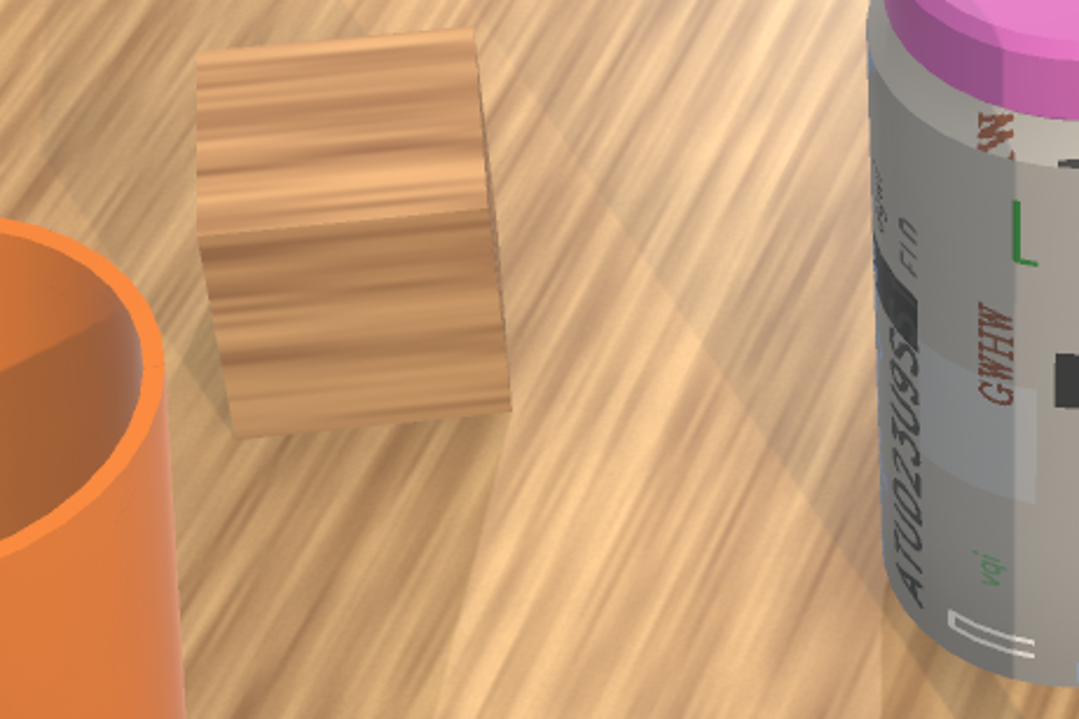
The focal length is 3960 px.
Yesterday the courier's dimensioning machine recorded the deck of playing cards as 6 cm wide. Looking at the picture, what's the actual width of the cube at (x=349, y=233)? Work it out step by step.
Distance from the camera ~ 67.0 cm
Edges: (200, 247), (494, 218)
Size in the image = sqrt((494 - 200)**2 + (247 - 218)**2) = 295 px
Actual size = distance from the camera * size in the image / focal length = 67.0 * 295 / 3960 = 5.0 cm
